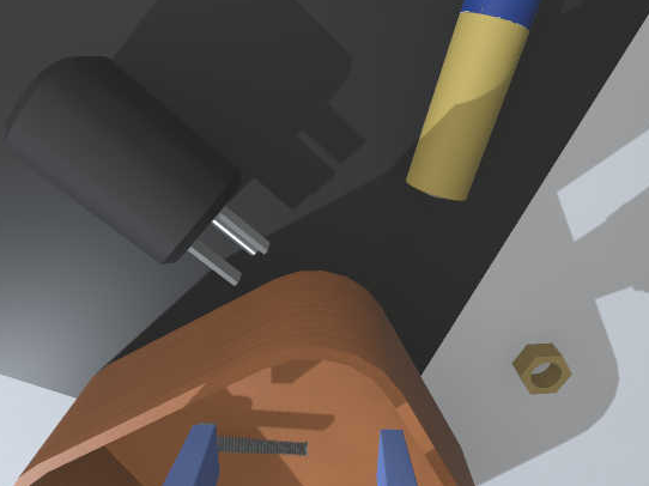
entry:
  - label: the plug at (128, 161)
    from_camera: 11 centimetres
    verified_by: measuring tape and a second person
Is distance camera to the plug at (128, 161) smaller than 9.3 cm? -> no
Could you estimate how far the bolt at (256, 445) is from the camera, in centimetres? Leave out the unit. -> 16.9
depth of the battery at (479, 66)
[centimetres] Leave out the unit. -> 12
